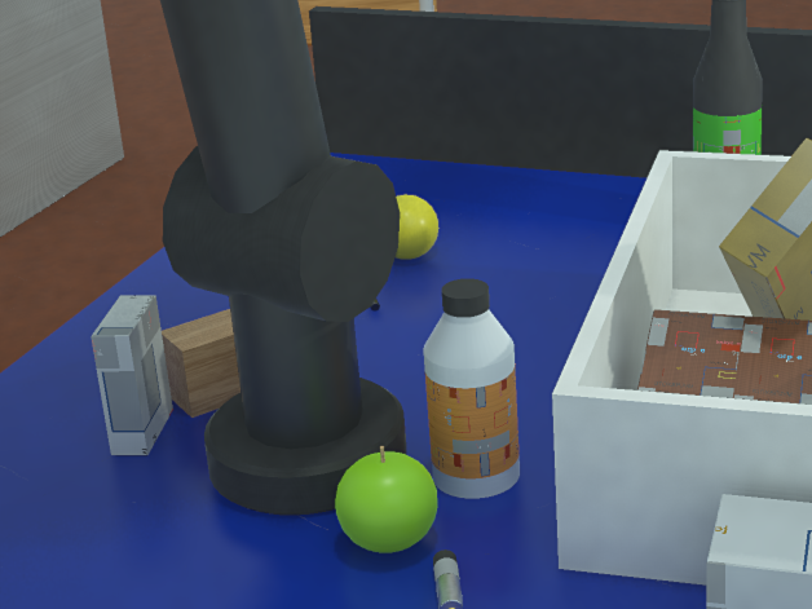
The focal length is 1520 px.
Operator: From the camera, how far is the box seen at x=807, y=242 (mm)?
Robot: around 979 mm
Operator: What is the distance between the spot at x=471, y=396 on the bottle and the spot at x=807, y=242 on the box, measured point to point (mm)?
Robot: around 238 mm
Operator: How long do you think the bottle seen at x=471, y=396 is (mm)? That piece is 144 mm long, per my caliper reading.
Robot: 144 mm
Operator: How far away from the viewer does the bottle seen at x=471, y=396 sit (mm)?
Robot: around 957 mm
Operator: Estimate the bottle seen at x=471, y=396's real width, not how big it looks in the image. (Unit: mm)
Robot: around 56 mm
